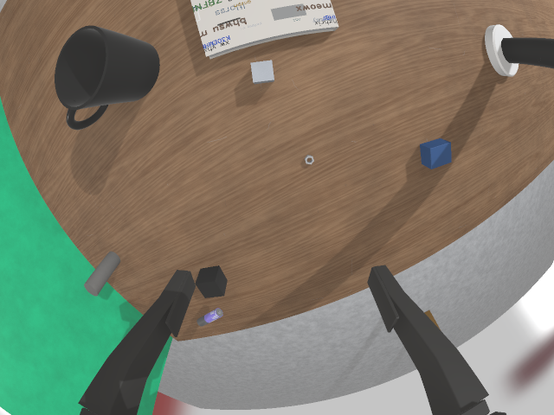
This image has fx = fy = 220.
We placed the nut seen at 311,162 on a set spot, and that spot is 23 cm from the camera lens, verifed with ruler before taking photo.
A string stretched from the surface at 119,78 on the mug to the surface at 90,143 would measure 14.7 cm.
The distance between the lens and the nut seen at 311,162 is 23 cm.
